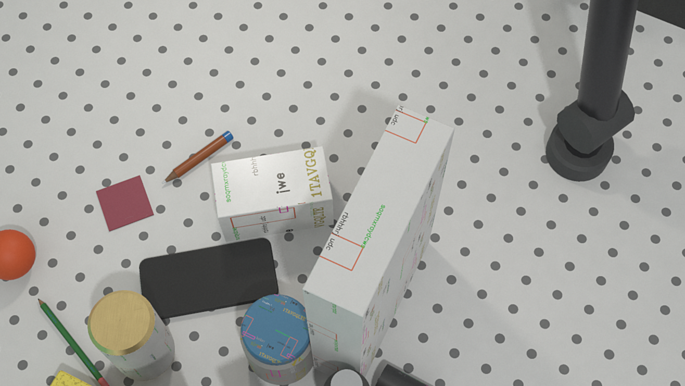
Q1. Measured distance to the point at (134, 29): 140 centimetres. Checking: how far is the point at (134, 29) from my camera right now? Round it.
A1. 140 centimetres.

